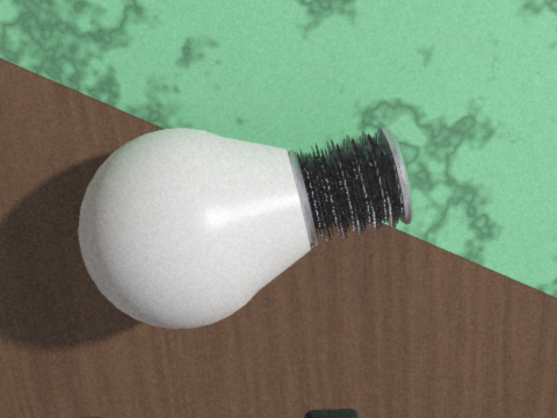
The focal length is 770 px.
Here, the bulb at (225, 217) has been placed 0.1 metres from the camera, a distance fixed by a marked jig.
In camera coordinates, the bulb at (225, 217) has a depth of 0.1 metres.
